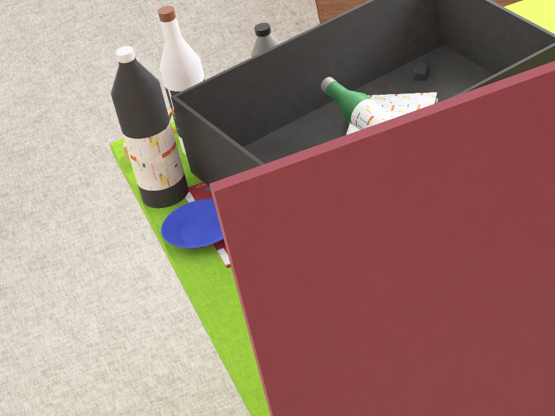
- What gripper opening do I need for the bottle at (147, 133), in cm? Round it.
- The bottle at (147, 133) measures 9 centimetres across.
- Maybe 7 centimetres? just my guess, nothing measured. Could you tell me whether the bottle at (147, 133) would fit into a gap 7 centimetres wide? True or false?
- False
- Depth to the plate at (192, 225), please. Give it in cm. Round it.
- The distance from the camera to the plate at (192, 225) is 302 centimetres.
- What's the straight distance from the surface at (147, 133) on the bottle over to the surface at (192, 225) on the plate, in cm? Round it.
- Straight-line distance, the surface at (147, 133) on the bottle to the surface at (192, 225) on the plate: 18 centimetres.
